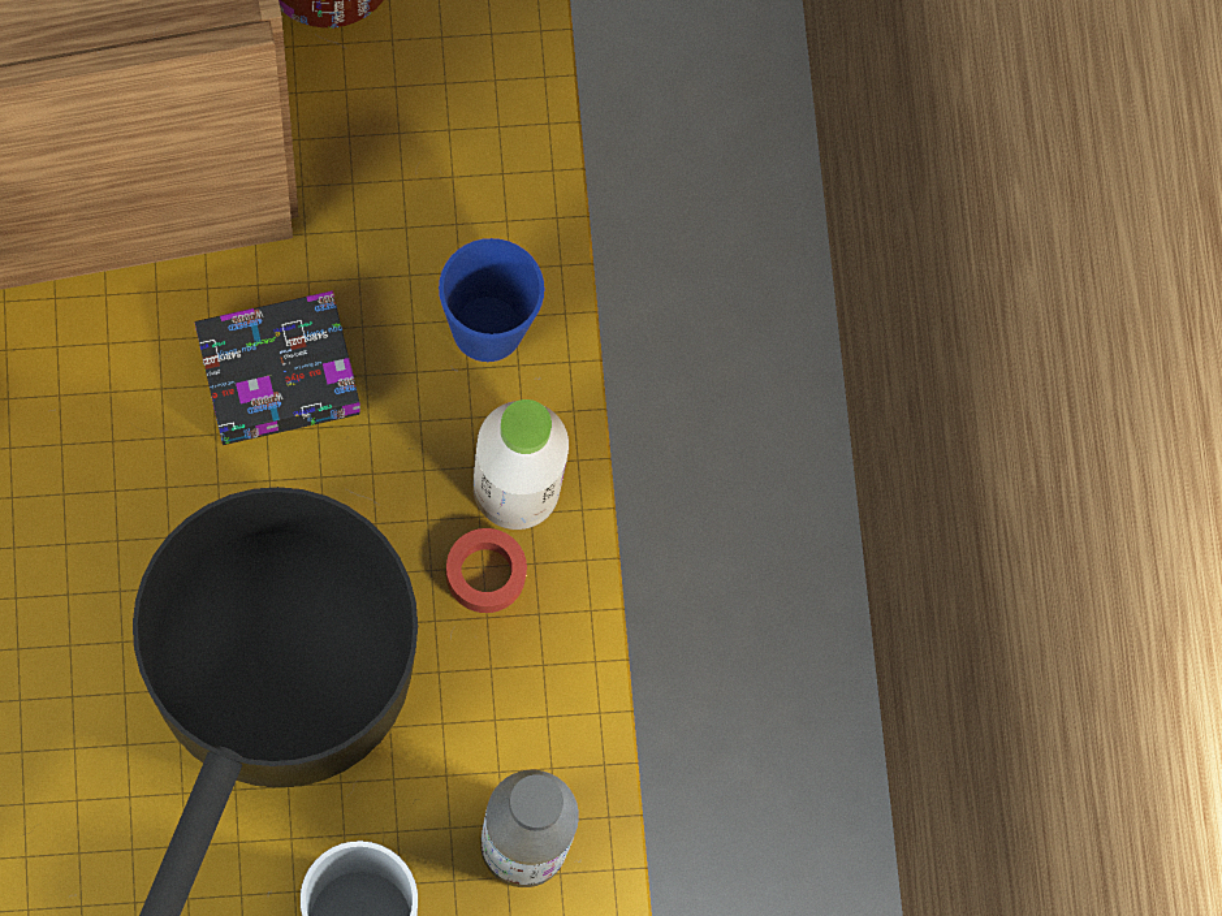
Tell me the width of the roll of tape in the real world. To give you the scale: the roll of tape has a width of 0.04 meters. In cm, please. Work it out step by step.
Actual size = 4.0 cm (as stated)
No estimate is needed, so the answer is 4.0 cm.
